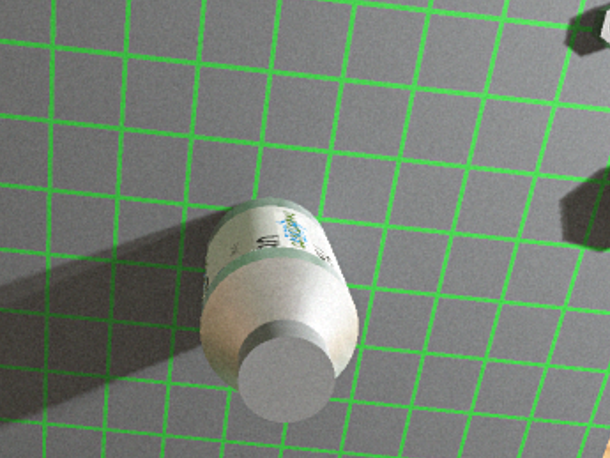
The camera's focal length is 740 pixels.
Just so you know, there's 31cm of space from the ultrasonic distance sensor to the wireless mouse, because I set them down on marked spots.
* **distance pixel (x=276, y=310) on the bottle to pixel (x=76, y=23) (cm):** 15
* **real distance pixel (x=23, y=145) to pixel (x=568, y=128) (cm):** 23
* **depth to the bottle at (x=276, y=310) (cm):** 24
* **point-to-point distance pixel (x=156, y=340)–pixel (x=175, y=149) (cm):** 9
